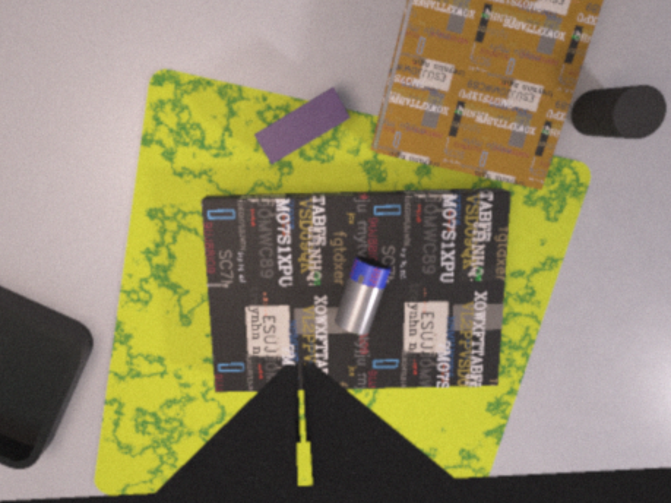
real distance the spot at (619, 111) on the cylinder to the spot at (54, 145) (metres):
0.38
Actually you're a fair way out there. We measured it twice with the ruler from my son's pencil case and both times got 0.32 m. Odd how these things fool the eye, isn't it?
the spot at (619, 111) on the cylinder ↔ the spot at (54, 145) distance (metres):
0.32
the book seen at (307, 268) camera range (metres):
0.35
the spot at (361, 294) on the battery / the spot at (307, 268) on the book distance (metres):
0.04
